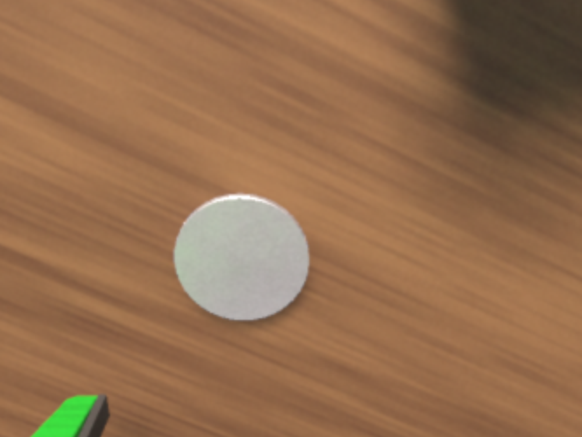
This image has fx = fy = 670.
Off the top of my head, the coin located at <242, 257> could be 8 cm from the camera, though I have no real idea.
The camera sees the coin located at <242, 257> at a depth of 12 cm.
